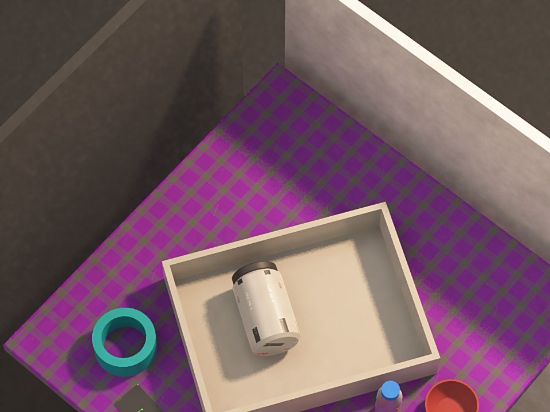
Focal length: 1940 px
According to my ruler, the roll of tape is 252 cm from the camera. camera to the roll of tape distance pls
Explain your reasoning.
Distance from the camera: about 252.0 cm (given)
There's nothing to calculate: the depth is 252.0 cm.
